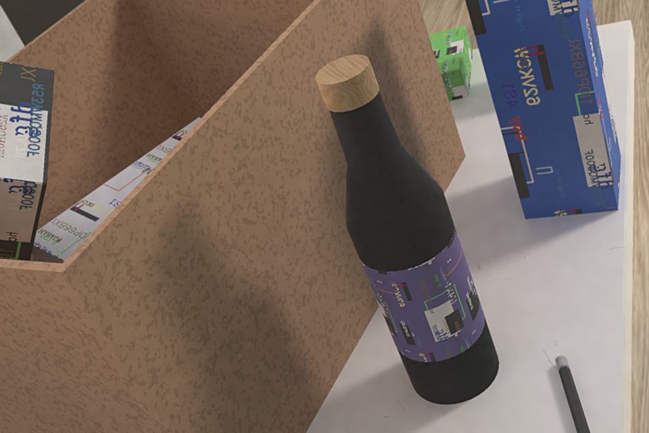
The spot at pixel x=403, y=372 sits 0.6m from the camera.
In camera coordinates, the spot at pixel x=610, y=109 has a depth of 0.67m.
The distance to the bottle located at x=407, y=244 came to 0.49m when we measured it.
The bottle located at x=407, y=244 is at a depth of 0.49m.
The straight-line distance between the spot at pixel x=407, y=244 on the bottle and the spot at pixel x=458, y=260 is 0.04m.
